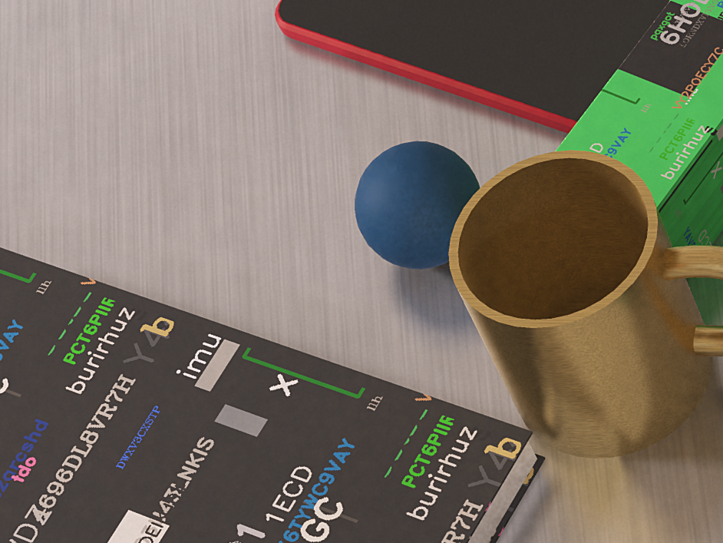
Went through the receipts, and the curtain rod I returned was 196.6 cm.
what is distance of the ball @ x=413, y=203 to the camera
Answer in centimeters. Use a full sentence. Relative to the camera, the ball @ x=413, y=203 sits at a depth of 116.1 cm.
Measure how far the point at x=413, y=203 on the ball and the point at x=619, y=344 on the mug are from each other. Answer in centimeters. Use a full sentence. The distance from the point at x=413, y=203 on the ball to the point at x=619, y=344 on the mug is 10.9 cm.
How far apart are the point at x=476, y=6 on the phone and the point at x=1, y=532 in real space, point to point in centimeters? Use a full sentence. Going straight from the point at x=476, y=6 on the phone to the point at x=1, y=532 covers 25.2 cm.
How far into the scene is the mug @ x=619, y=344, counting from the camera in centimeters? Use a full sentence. The mug @ x=619, y=344 sits 108.2 cm from the camera.
